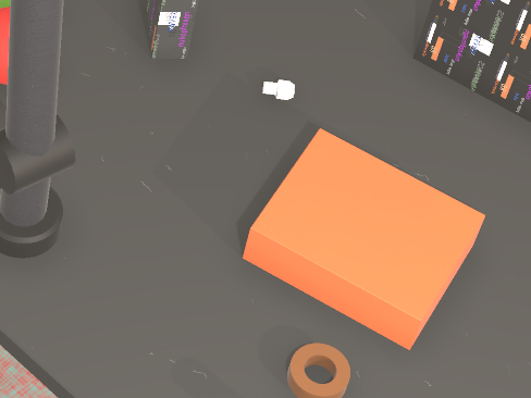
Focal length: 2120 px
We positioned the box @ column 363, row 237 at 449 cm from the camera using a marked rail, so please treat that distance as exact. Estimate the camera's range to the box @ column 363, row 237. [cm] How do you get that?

Depth = 449.0 cm, as given
There's nothing to calculate: the depth is 449.0 cm.
